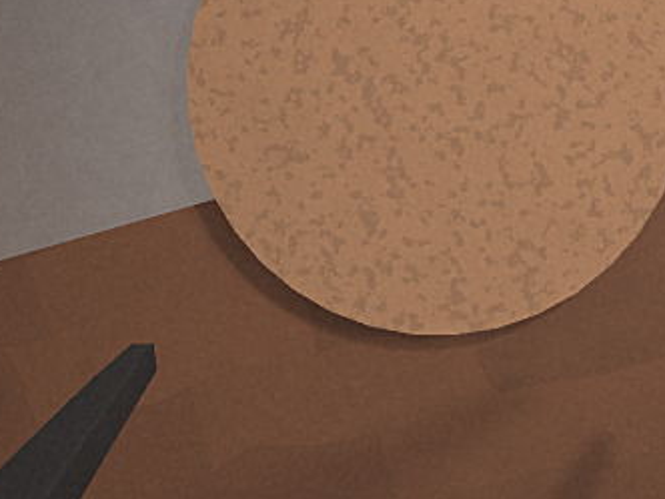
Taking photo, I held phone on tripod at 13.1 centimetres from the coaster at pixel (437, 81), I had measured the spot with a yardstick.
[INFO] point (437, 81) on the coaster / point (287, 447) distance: 7.5 centimetres
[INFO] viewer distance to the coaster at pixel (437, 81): 13.1 centimetres
